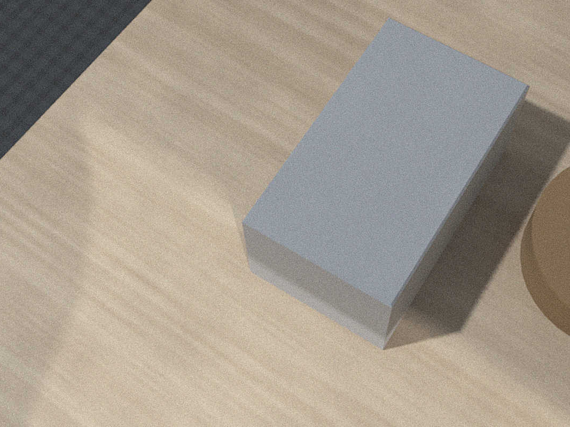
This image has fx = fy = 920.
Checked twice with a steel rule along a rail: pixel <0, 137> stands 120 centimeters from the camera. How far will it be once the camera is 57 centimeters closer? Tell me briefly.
That would be 63 centimeters.
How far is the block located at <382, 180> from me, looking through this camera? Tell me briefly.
26.6 centimeters.
